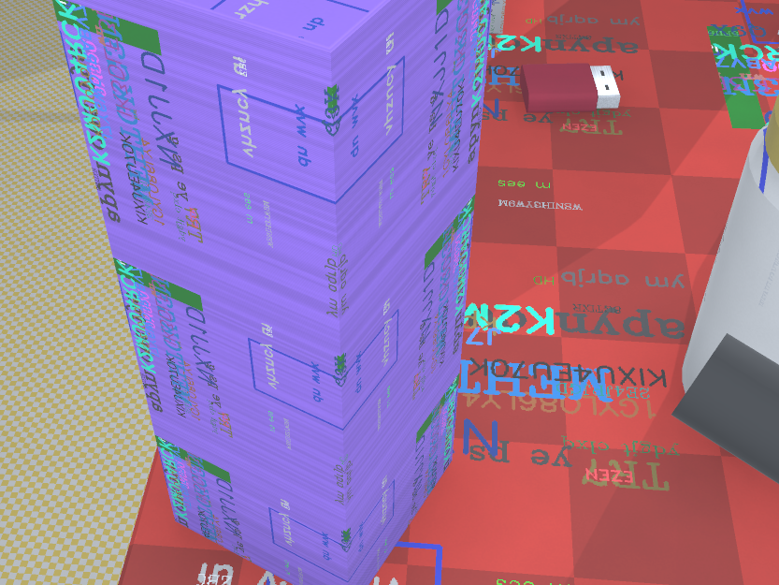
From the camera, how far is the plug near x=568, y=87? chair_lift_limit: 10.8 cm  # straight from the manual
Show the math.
Physical size ≈ 4.9 cm
Opposite edges: (521, 88), (616, 86)
Apparent size = √((616 - 521)² + (88 - 86)²) = 95 px
Focal length ≈ 1060 px
Depth = focal length × physical size / apparent size = 1060 × 4.9 / 95 = 54.7 cm
